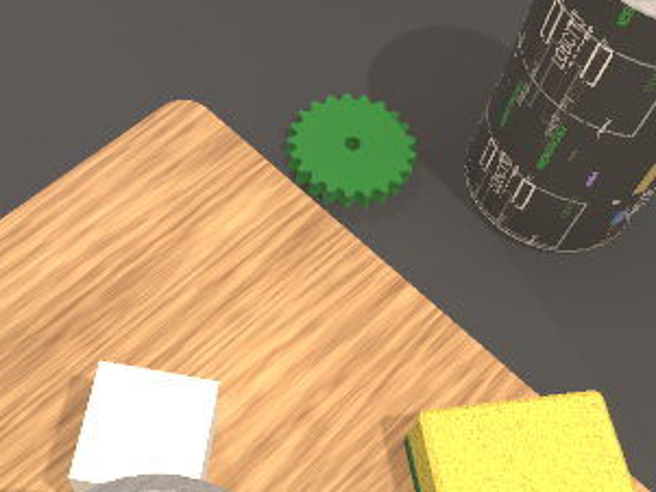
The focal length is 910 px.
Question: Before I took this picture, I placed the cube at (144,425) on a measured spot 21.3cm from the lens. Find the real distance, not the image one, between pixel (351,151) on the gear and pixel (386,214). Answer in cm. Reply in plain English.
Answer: The 3D distance between pixel (351,151) on the gear and pixel (386,214) comes to 2.3cm.

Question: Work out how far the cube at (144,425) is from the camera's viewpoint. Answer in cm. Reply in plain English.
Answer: Along the camera's viewing axis, the cube at (144,425) is 21.3cm out.

